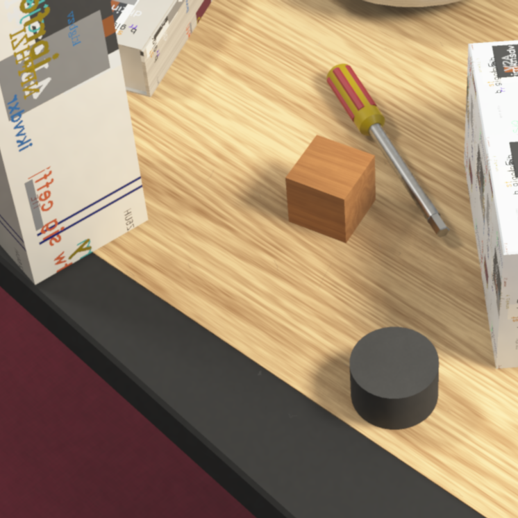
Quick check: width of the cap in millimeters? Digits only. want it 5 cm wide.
38

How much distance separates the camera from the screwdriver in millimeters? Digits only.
875

